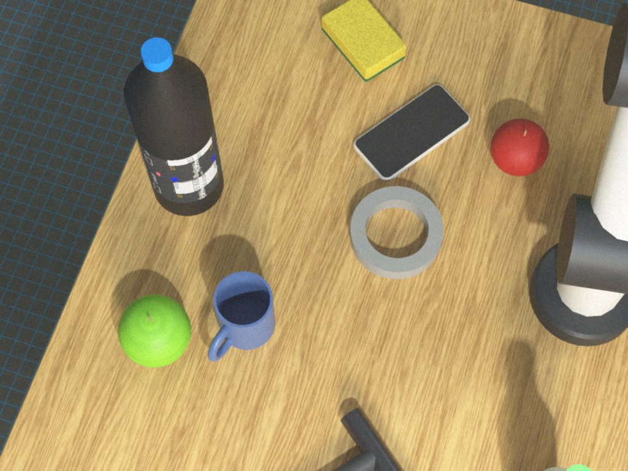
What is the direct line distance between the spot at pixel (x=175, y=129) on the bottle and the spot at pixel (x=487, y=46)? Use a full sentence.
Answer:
The distance from the spot at pixel (x=175, y=129) on the bottle to the spot at pixel (x=487, y=46) is 496 mm.
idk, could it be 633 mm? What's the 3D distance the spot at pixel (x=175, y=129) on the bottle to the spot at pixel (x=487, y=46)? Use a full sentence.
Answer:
A straight line from the spot at pixel (x=175, y=129) on the bottle to the spot at pixel (x=487, y=46) would be 496 mm long.
